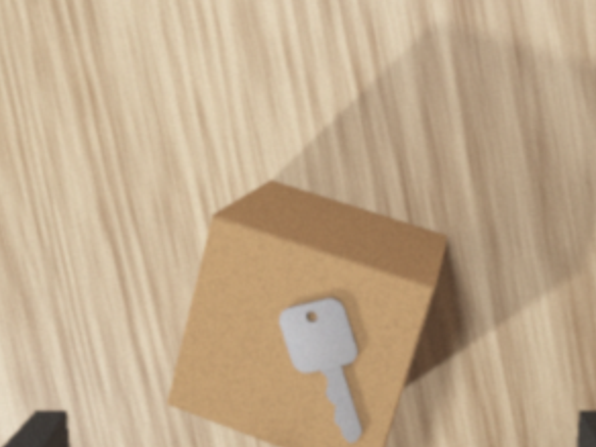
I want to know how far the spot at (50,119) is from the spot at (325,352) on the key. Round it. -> Approximately 17 cm
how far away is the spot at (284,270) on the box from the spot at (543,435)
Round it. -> Approximately 14 cm
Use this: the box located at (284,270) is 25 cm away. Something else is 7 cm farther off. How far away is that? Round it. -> 32 cm
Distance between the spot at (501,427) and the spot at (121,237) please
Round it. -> Approximately 18 cm
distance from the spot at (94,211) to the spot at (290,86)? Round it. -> Approximately 11 cm
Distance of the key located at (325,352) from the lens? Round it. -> Approximately 25 cm
